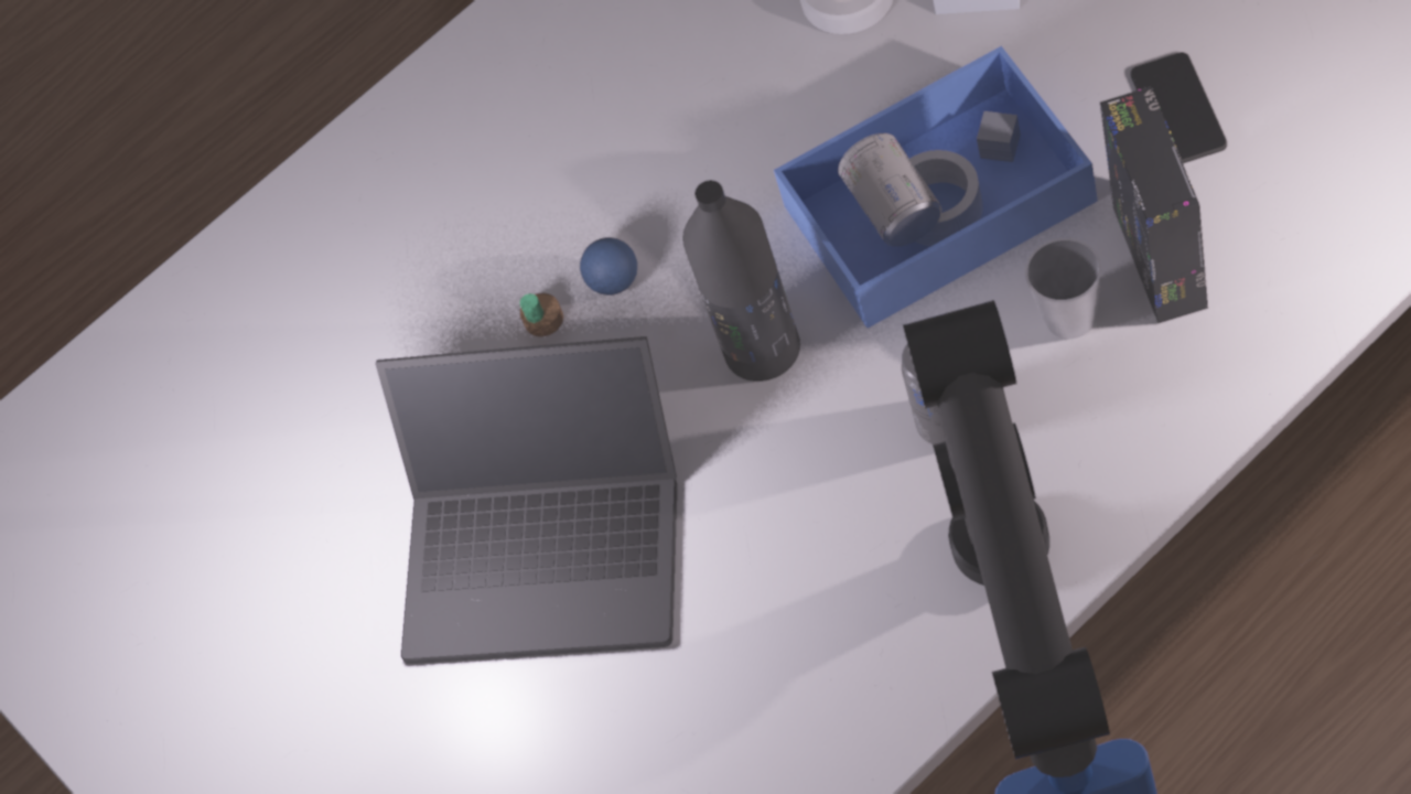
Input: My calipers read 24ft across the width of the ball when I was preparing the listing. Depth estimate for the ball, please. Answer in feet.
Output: 10.5ft.
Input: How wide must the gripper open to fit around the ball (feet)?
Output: It looks closer to 0.2ft, so I'd double-check that 24ft.
